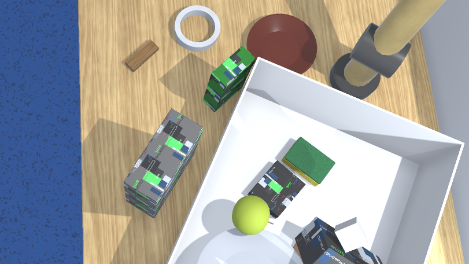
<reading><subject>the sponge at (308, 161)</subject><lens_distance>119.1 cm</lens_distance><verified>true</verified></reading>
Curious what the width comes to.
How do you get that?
Depth ≈ 119.1 cm (your figure)
Edge pixels: (290, 148), (326, 175)
Size in pixels = √((326 − 290)² + (175 − 148)²) = 45 px
Focal length ≈ 590 px
Physical size = depth × size in pixels / focal length = 119.1 × 45 / 590 = 9.1 cm
